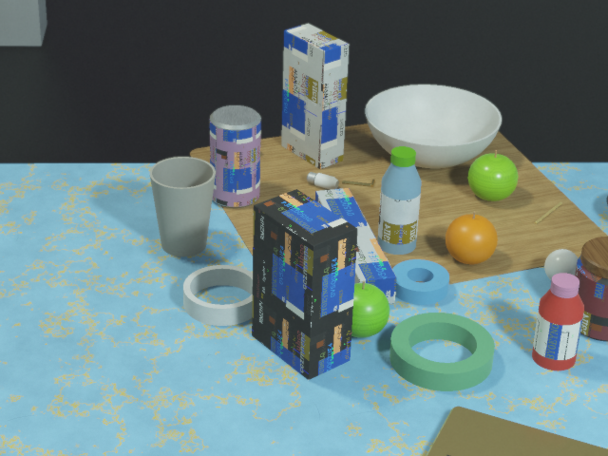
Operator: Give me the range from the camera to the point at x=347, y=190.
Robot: about 1.77 m
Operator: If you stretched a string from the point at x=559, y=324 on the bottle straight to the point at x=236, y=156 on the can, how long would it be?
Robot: about 0.49 m
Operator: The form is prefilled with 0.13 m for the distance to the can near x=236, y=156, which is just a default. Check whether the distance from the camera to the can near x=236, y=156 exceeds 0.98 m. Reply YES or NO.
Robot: YES
